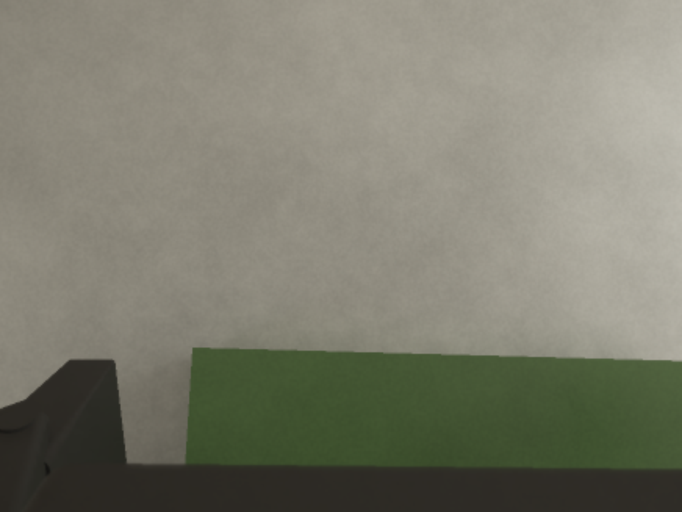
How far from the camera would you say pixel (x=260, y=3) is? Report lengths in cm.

21.4

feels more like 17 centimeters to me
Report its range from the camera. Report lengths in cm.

21.4

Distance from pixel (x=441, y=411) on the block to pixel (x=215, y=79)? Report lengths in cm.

9.3

